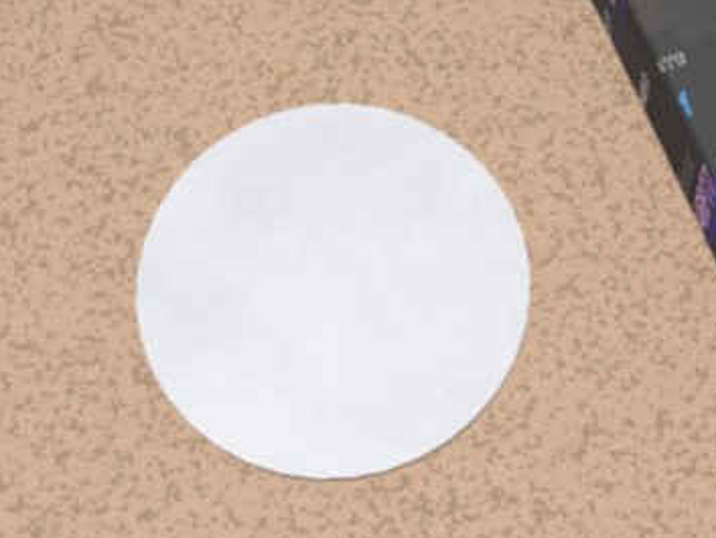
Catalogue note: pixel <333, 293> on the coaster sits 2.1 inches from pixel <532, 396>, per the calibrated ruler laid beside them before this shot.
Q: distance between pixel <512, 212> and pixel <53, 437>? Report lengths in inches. 4.8 inches
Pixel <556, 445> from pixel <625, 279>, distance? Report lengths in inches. 1.7 inches
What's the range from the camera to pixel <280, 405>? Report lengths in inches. 20.6 inches
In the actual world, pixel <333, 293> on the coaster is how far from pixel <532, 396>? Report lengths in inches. 2.1 inches
